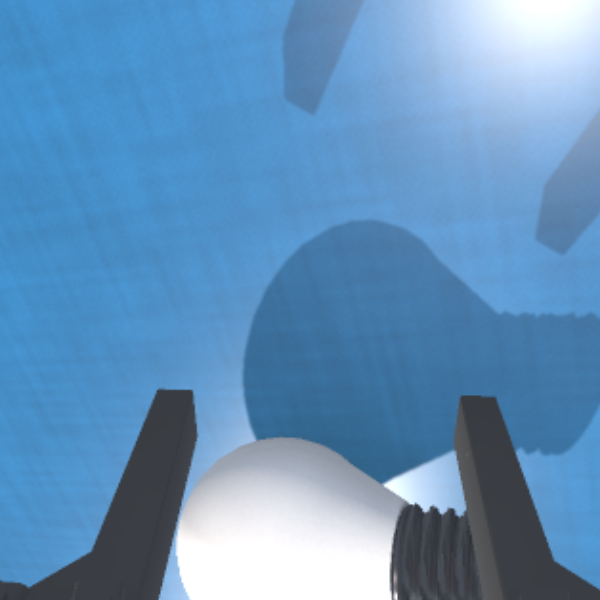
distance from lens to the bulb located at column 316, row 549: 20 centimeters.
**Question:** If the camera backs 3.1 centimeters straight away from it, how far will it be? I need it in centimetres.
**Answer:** 23.1 centimeters.

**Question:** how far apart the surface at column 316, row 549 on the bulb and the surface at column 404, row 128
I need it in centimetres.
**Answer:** 11.1 centimeters.

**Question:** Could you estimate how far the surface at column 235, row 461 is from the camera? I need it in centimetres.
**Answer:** 21.9 centimeters.

